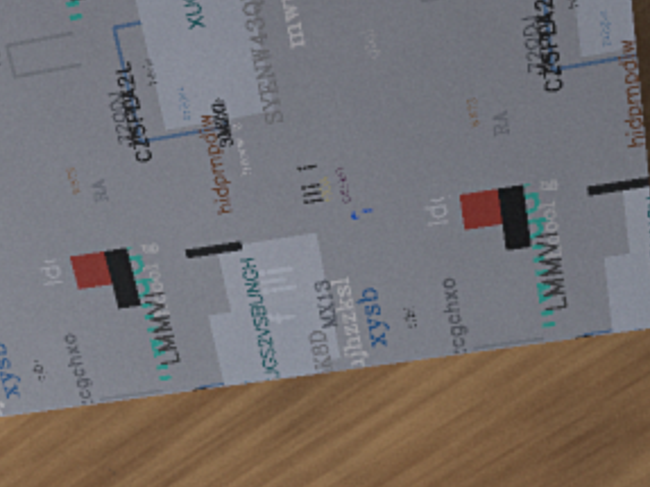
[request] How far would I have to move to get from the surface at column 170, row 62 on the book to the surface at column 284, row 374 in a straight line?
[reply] 94 mm
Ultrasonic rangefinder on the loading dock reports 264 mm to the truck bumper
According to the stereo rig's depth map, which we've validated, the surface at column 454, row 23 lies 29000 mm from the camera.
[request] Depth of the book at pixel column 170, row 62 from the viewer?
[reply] 305 mm
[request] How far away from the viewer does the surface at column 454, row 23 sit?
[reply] About 302 mm, going by the photo. Is 29000 mm a typo?
